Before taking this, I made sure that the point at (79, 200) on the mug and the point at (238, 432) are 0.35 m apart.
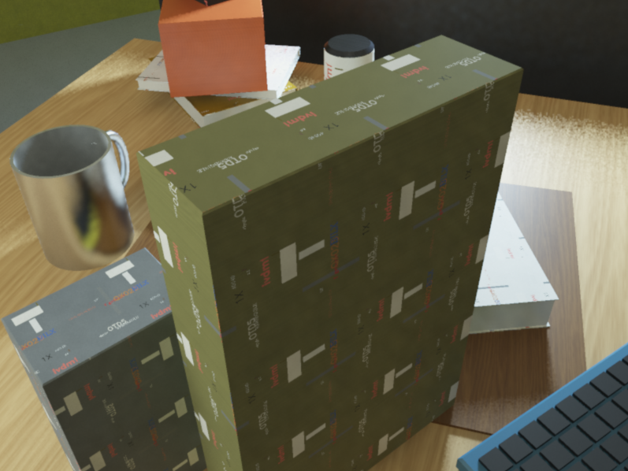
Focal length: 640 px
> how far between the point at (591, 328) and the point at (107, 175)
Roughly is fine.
About 0.48 m
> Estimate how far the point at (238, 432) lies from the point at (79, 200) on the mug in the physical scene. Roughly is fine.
0.35 m
